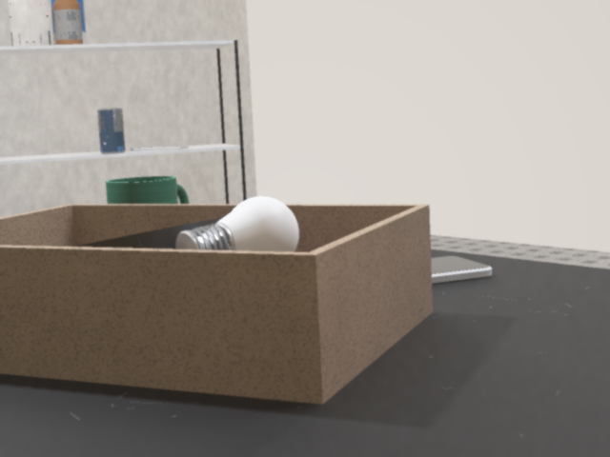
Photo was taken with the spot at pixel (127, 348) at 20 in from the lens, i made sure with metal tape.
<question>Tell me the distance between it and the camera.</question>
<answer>20 in</answer>
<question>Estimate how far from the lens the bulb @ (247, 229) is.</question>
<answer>Approx. 22 in</answer>
